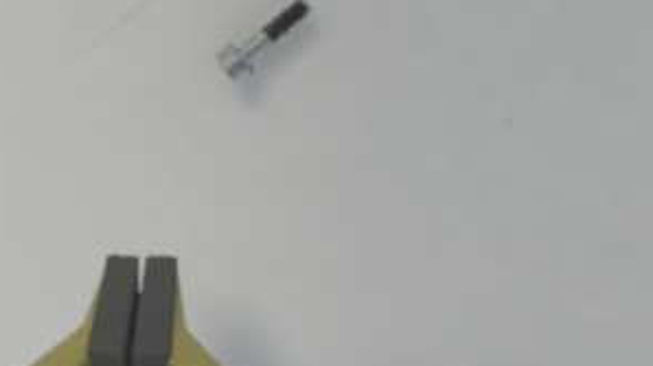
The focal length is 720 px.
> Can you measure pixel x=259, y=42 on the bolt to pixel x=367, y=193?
~45 millimetres
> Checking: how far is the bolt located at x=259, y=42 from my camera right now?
135 millimetres.
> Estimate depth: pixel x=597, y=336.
195 millimetres.
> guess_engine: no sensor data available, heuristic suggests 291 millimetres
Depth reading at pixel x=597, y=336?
Estimated at 195 millimetres.
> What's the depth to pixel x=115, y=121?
143 millimetres.
